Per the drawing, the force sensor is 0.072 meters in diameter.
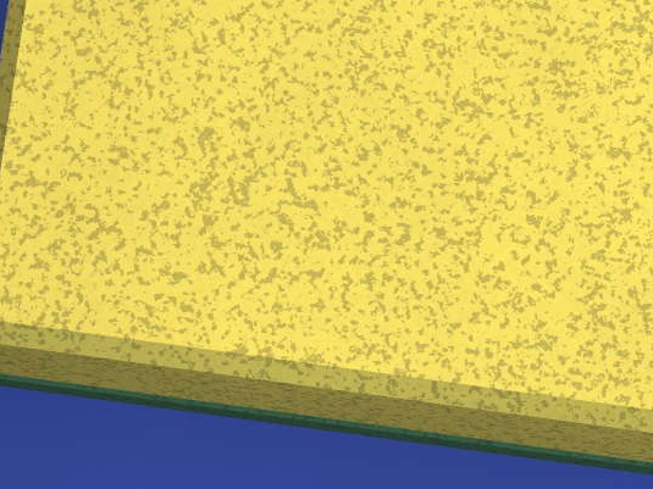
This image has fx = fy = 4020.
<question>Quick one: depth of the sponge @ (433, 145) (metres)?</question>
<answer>I'd estimate 0.423 meters.</answer>
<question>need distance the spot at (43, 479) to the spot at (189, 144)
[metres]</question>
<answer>Straight line: 0.043 meters.</answer>
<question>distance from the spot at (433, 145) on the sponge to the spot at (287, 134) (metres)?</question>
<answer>0.015 meters</answer>
